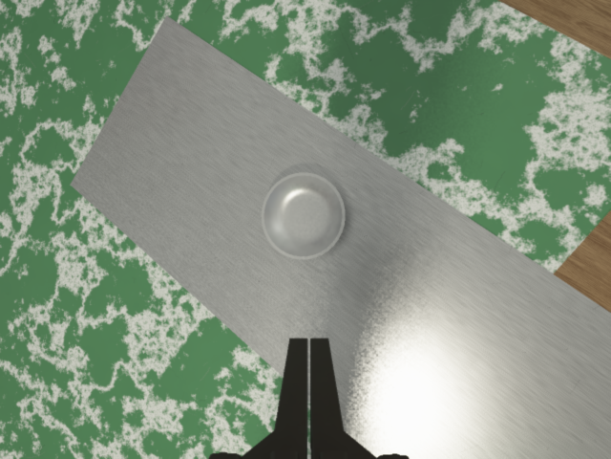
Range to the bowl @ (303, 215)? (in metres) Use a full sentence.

The camera depth at the bowl @ (303, 215) is 0.335 m.

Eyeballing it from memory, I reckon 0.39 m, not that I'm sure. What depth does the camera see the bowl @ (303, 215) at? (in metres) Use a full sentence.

The camera is separated from the bowl @ (303, 215) by 0.335 m.

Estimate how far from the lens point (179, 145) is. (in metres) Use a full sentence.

The camera sees point (179, 145) at a depth of 0.377 m.

